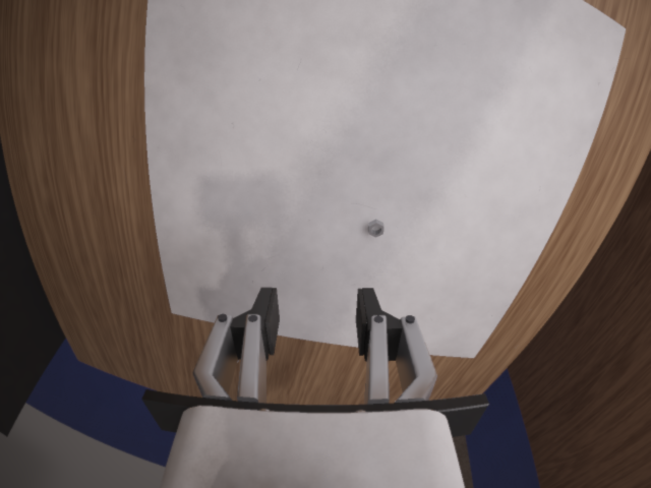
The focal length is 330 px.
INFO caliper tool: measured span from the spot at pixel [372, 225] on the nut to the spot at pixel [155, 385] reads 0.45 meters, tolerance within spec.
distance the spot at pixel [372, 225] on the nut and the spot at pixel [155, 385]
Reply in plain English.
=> A straight line from the spot at pixel [372, 225] on the nut to the spot at pixel [155, 385] would be 0.45 meters long.
